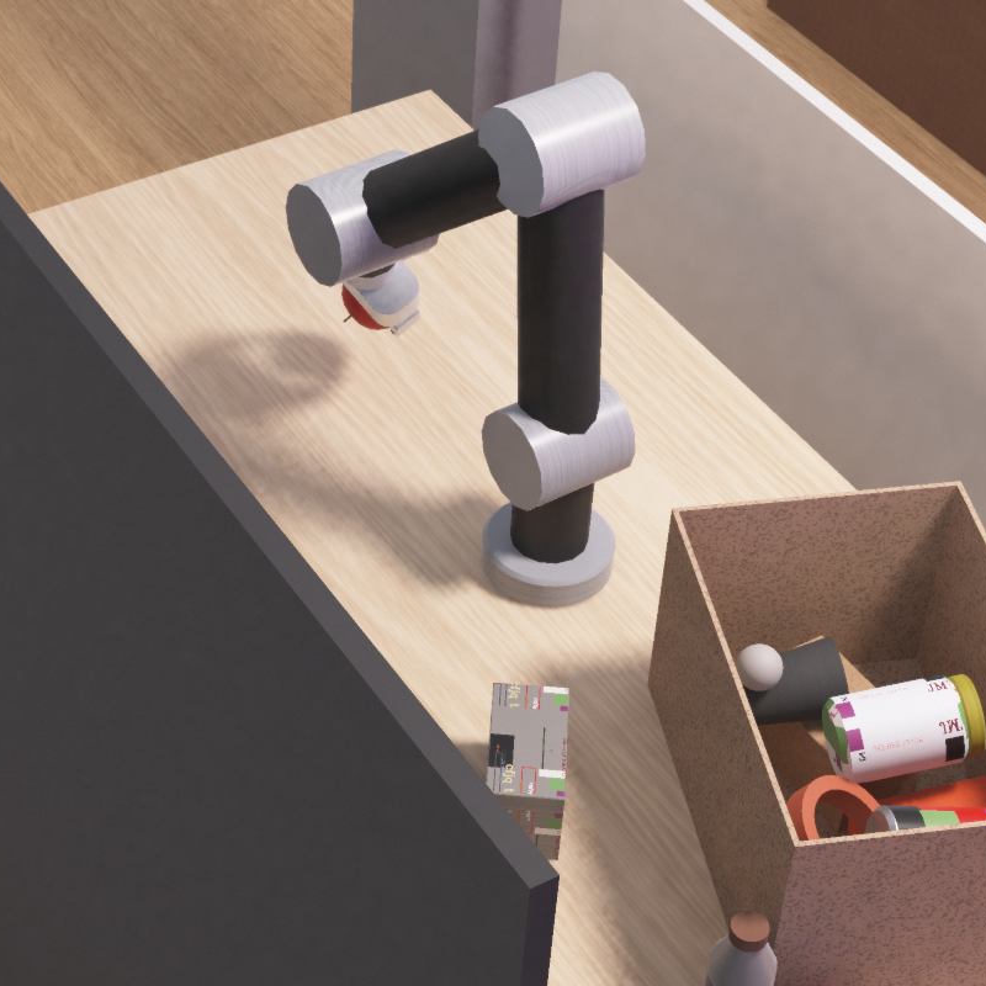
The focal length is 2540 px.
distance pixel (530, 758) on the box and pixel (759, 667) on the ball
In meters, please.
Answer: The distance from pixel (530, 758) on the box to pixel (759, 667) on the ball is 0.21 metres.
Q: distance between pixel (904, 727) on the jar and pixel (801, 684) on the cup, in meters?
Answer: The direct distance between pixel (904, 727) on the jar and pixel (801, 684) on the cup works out to 0.11 metres.
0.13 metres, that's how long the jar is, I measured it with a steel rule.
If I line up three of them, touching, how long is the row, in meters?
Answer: It works out to 0.39 metres.
